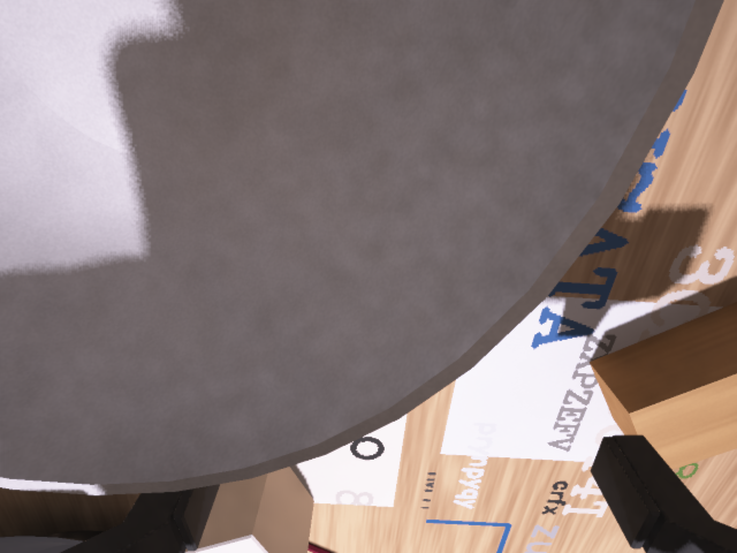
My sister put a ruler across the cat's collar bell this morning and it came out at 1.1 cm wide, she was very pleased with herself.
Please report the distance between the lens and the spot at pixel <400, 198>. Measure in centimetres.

8.7 cm

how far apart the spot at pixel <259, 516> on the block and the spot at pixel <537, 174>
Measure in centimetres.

13.2 cm

